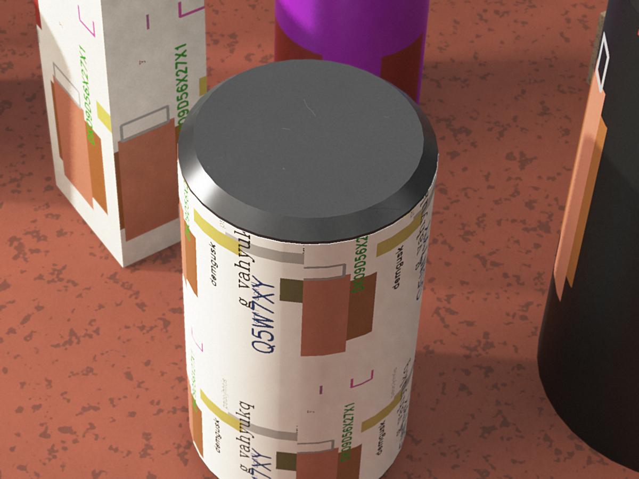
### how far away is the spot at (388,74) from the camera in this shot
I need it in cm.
Depth: 54.8cm.

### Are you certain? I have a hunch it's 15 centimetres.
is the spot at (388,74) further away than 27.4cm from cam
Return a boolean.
True

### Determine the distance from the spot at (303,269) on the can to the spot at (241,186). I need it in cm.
Approximately 2.5cm.

